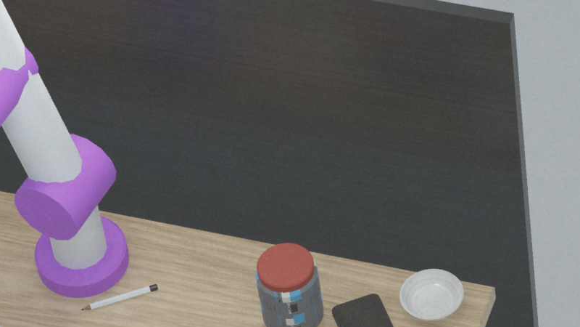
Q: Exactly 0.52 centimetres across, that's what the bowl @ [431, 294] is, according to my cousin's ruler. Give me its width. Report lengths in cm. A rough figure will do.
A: That 0.52 centimetres doesn't fit this picture. I'd estimate 9 centimetres.
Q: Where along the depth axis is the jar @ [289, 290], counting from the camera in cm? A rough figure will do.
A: 476 centimetres
